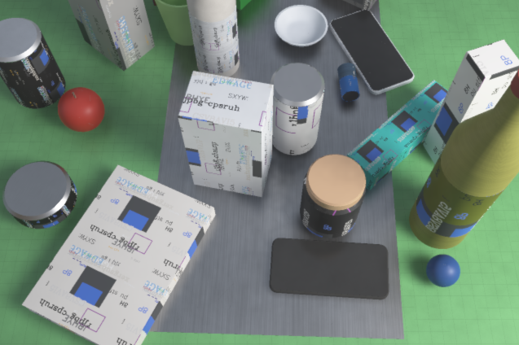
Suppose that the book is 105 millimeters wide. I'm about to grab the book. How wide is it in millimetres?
105 millimeters.
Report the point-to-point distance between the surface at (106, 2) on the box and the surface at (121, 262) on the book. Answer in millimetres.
239 millimeters.
